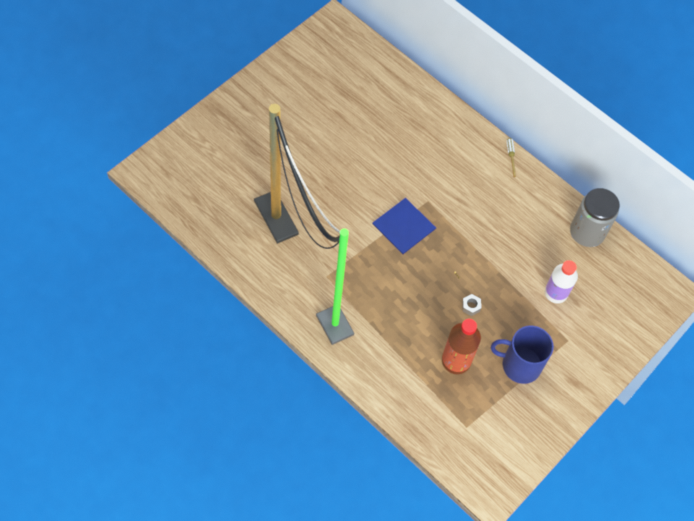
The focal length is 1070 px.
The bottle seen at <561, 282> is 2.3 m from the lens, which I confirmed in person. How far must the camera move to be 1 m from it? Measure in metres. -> 1.3
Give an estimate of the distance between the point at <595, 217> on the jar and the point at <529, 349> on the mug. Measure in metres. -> 0.32
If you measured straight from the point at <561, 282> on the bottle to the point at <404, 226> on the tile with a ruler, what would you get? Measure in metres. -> 0.38
